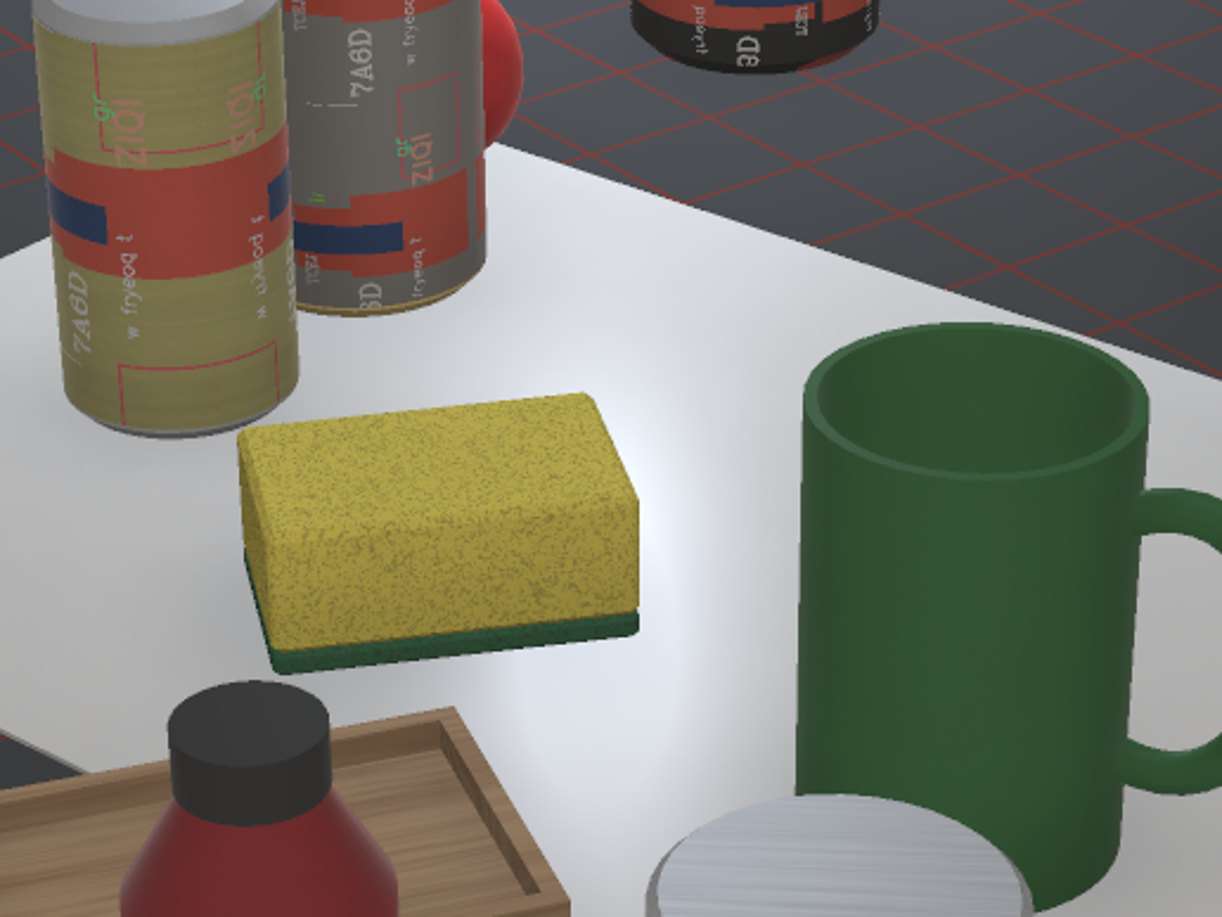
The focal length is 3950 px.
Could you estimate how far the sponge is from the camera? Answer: roughly 96 cm
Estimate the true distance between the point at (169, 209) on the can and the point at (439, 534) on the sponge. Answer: roughly 14.1 cm
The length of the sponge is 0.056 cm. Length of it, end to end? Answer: About 10 cm, going by the photo. Is 0.056 cm a typo?
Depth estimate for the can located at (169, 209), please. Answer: roughly 104.5 cm
